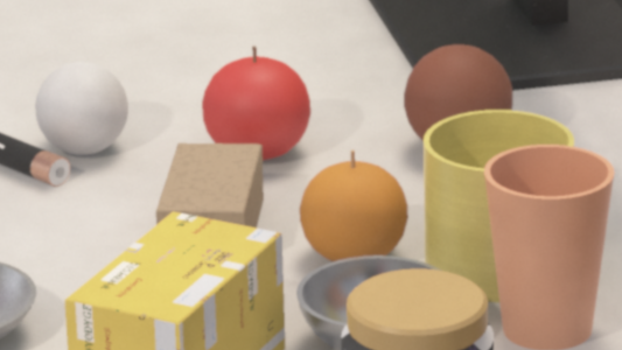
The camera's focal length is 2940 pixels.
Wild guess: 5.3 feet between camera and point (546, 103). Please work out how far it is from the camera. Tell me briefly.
6.1 feet from the camera.
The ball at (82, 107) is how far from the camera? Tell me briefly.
The camera is 5.8 feet from the ball at (82, 107).
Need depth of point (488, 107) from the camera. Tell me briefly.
It's about 5.8 feet away.
